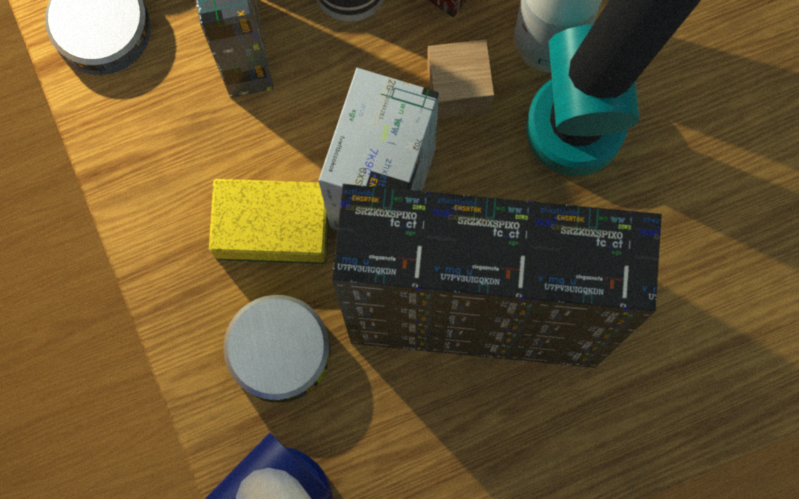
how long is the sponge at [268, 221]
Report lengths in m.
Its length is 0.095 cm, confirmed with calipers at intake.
0.095 cm can't be right. It looks like about 0.095 meters.

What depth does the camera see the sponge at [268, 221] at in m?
approximately 1.137 meters

